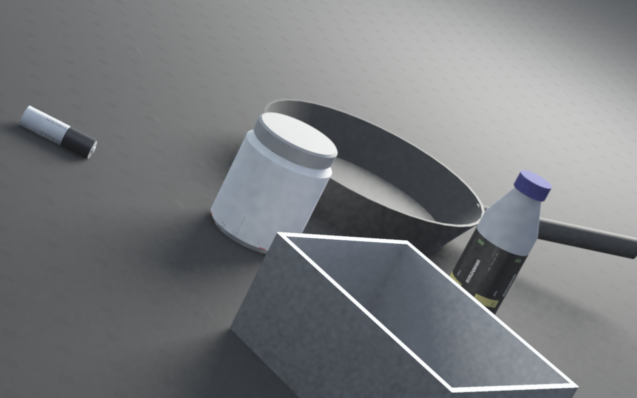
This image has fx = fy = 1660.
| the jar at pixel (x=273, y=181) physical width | 0.08 metres |
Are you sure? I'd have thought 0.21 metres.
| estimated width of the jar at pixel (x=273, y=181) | 0.08 metres |
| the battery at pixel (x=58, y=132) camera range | 1.4 metres |
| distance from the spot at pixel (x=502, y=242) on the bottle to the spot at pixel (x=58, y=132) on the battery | 0.39 metres |
